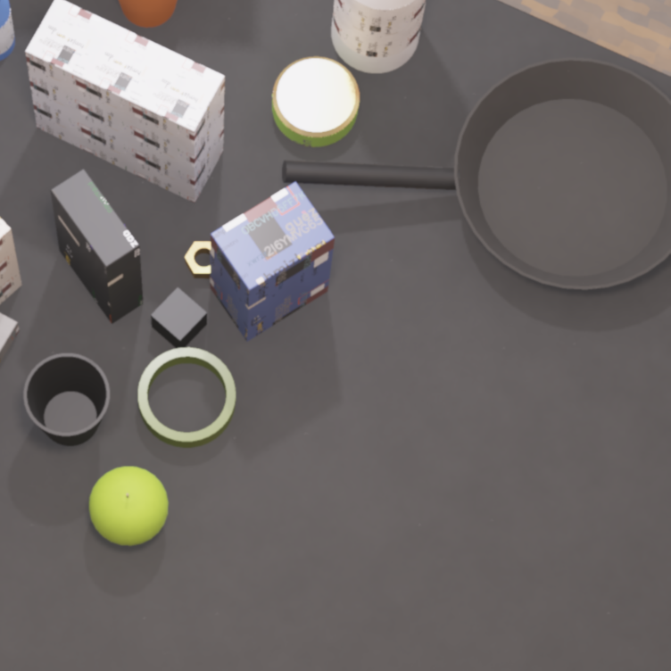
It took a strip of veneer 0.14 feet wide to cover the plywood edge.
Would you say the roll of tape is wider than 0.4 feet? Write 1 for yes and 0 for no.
0
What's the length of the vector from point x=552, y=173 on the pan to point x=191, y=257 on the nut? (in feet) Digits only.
1.2
